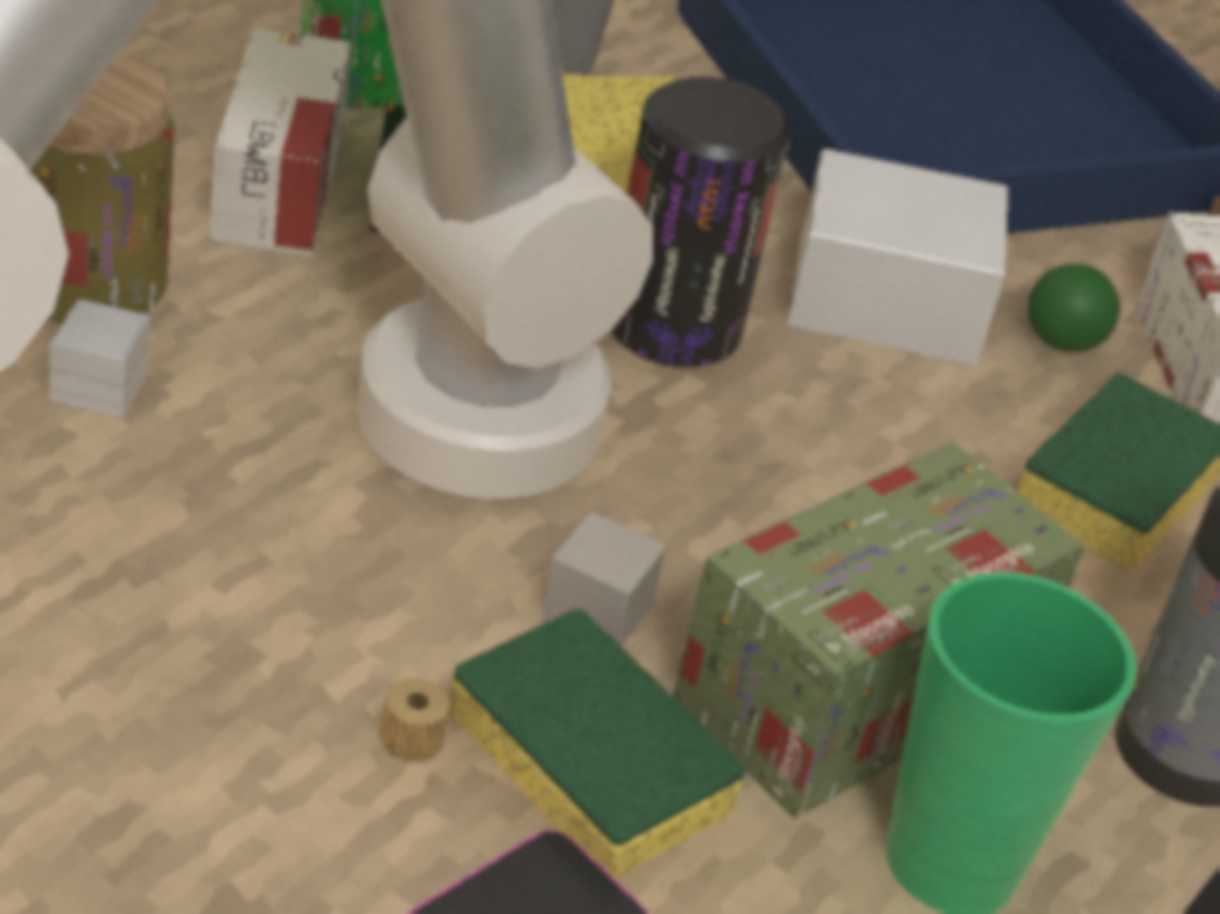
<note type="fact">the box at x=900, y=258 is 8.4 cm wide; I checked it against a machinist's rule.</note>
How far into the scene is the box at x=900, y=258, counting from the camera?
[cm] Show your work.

True span = 8.4 cm (given)
Endpoints: (804, 238), (1001, 278)
Span in pixels = sqrt((1001 - 804)**2 + (278 - 238)**2) = 201 px
Focal length ~ 2330 px
Depth = focal length * true span / span in pixels = 2330 * 8.4 / 201 = 97.4 cm
